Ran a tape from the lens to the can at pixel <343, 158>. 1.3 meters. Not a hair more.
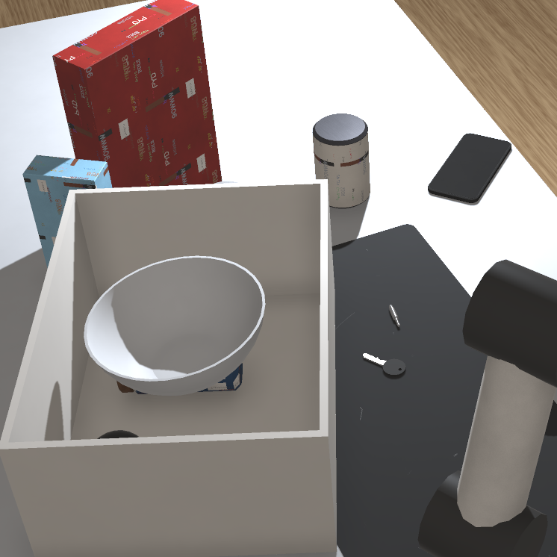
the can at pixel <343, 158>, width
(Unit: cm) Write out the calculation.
Depth ≈ 130.0 cm (given)
Opposite edges: (314, 163), (368, 159)
Size in the image = sqrt((368 - 314)^2 + (163 - 159)^2) = 54 px
Focal length ≈ 1200 px
Real size = depth * size in the image / focal length = 130.0 * 54 / 1200 = 5.8 cm
